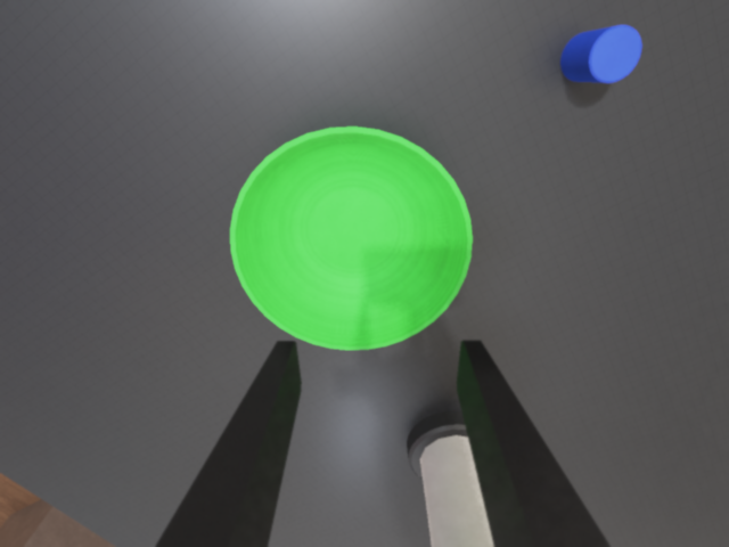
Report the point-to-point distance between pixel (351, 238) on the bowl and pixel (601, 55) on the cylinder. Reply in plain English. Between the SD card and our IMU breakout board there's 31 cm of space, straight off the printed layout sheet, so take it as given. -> About 18.9 cm.
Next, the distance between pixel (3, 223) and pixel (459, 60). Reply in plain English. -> The distance is about 35.3 cm.
